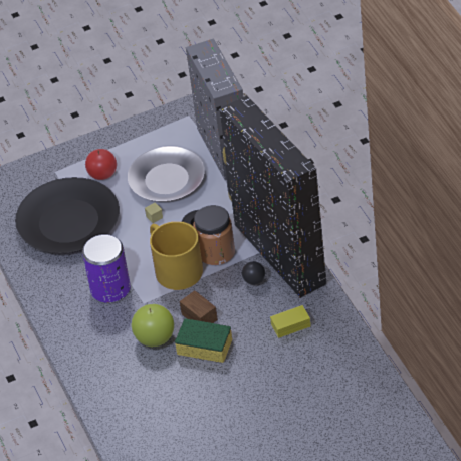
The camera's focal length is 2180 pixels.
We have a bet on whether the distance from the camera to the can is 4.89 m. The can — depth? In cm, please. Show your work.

Real size: about 12.4 cm
Edge pixels: (99, 235), (113, 301)
Size in pixels = sqrt((113 - 99)^2 + (301 - 235)^2) = 67 px
Distance = focal length * real size / size in pixels = 2180 * 12.4 / 67 = 403.5 cm
